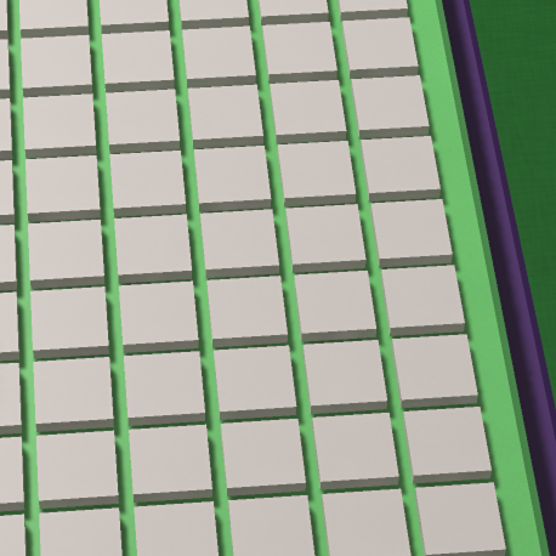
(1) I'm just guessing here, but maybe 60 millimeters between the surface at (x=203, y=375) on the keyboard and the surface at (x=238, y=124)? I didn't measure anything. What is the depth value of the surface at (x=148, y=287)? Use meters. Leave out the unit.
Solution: 0.493
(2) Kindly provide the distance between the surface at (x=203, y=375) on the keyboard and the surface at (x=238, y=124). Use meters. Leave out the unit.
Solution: 0.069
